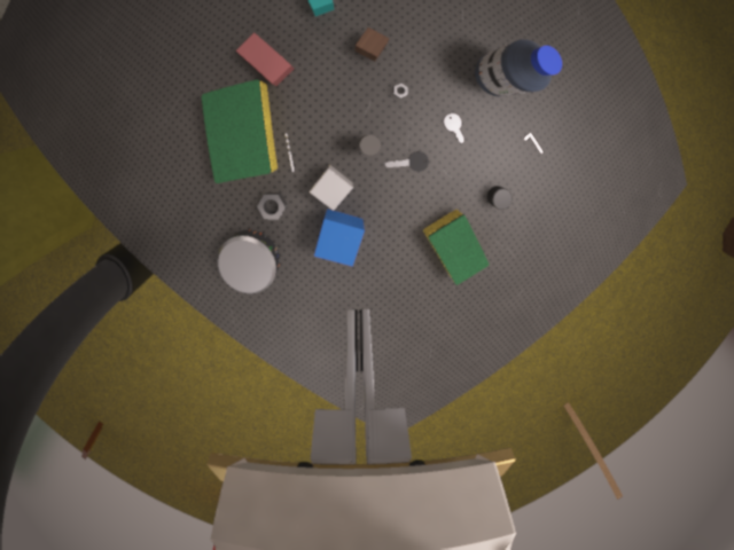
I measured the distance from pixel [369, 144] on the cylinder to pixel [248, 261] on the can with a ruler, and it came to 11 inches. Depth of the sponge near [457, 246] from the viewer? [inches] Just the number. 20.1
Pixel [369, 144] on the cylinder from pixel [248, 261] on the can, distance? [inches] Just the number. 11
